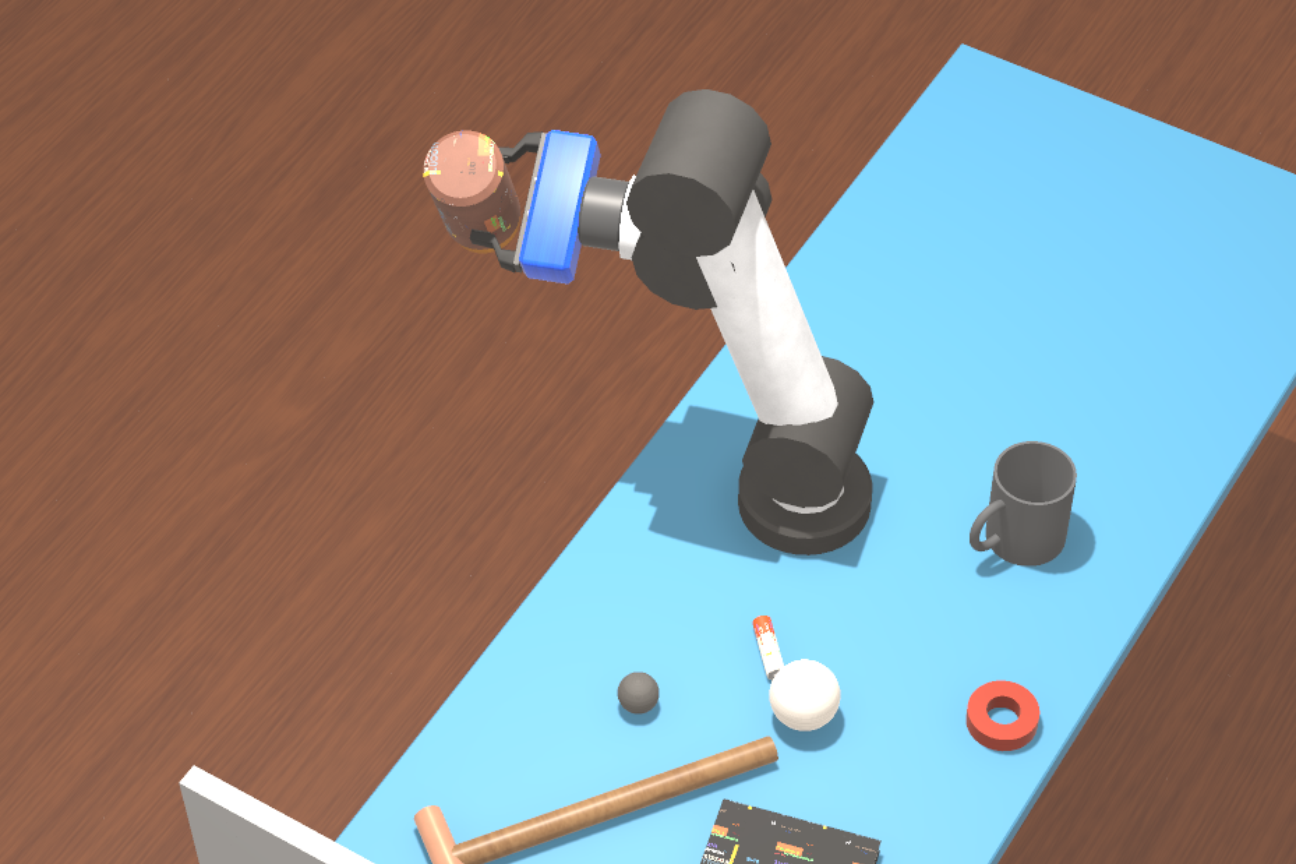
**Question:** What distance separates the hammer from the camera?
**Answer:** 2.65 m

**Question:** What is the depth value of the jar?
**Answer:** 2.62 m

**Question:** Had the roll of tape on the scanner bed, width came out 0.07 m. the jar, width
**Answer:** 0.07 m

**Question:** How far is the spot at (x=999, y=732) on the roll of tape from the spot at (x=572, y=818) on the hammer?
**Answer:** 0.43 m

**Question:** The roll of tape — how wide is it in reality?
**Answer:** 0.07 m

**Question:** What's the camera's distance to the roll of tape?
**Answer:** 2.84 m

